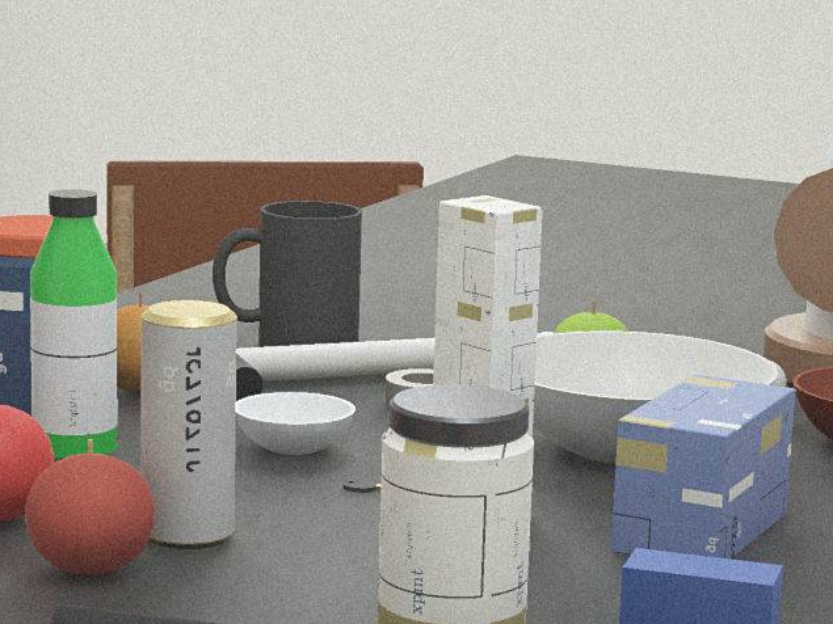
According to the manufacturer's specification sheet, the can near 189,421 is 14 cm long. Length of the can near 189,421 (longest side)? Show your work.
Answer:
Real size = 14.0 cm (your figure)
Answer: 14.0 cm
